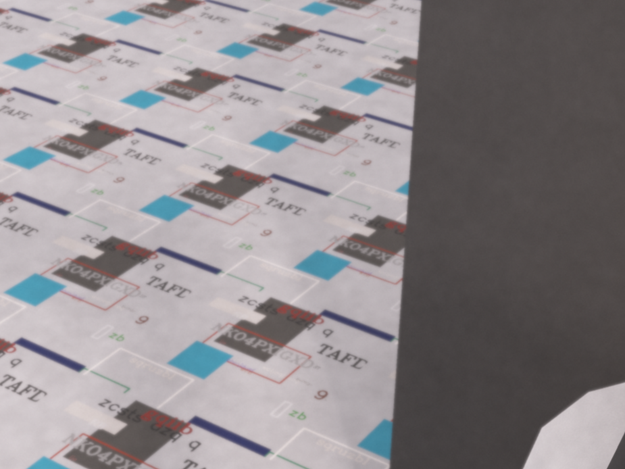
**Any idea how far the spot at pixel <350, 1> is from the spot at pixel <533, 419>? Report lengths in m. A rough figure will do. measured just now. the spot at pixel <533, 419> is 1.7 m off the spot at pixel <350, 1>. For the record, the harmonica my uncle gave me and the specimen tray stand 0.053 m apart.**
1.7 m

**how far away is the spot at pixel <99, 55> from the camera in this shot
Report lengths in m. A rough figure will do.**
2.4 m

